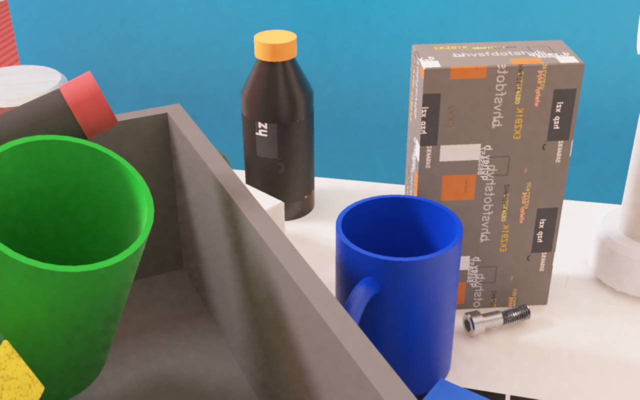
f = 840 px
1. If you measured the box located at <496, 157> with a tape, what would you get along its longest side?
17 centimetres
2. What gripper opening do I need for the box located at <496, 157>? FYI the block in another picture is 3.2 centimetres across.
9.5 centimetres
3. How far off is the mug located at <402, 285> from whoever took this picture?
43.5 centimetres
